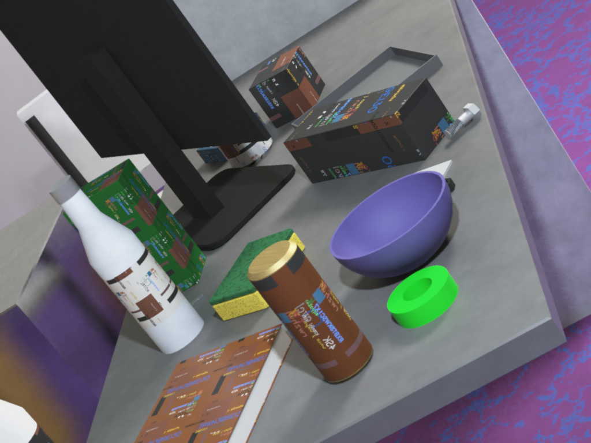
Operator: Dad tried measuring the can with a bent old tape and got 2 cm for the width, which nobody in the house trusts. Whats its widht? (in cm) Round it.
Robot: 5
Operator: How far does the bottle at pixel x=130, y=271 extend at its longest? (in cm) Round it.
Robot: 24
